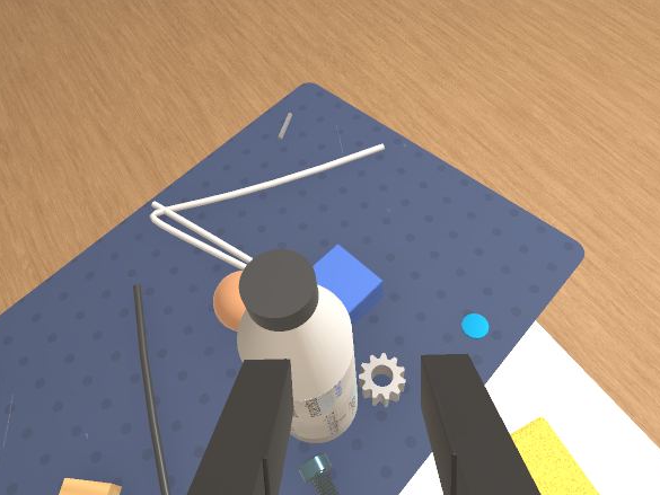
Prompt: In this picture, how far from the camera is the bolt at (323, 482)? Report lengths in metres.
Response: about 0.306 meters

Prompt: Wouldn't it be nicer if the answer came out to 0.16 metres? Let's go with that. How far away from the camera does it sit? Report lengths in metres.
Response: about 0.306 meters

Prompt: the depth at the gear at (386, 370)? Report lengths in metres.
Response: about 0.341 meters

